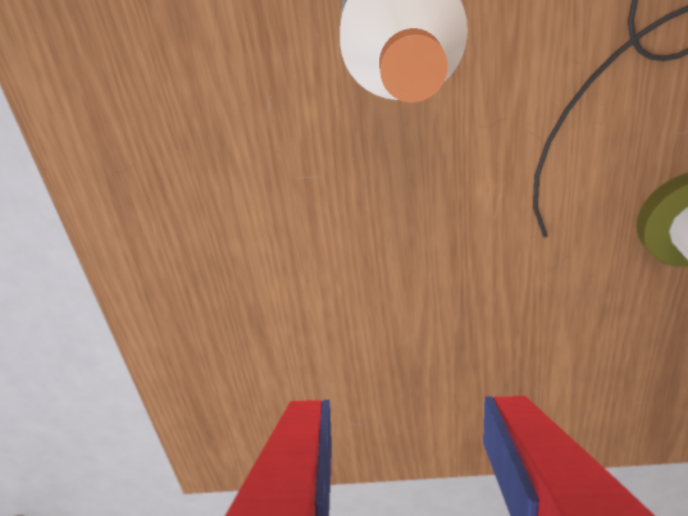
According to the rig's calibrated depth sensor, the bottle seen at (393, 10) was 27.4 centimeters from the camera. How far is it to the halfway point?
It works out to 13.7 centimeters.
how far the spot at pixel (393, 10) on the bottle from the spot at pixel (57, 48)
Straight line: 31.5 centimeters.
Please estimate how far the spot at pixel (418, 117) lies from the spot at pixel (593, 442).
It comes to 46.7 centimeters.
